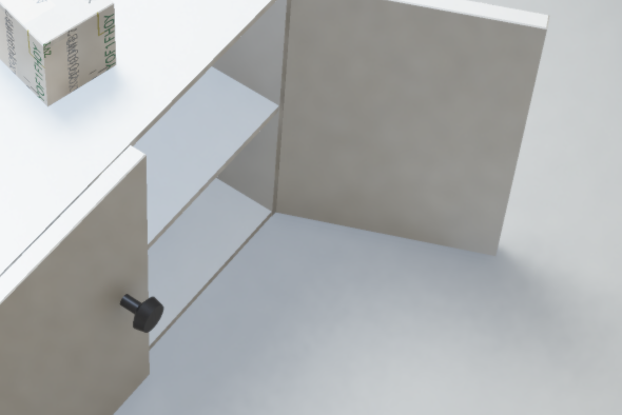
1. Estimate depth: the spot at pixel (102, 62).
4.7 feet
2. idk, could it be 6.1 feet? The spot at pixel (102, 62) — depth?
4.7 feet
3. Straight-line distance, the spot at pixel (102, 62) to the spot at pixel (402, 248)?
1.3 feet
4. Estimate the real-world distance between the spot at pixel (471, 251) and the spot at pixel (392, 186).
0.3 feet
